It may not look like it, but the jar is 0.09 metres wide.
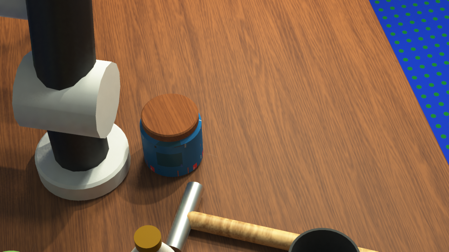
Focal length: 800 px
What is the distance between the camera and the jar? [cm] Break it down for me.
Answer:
True size: about 9.0 cm (as stated)
Edges: (141, 138), (201, 132)
Size in the image = sqrt((201 - 141)^2 + (138 - 132)^2) = 60 px
Depth = focal length * true size / size in the image = 800 * 9.0 / 60 = 120.0 cm
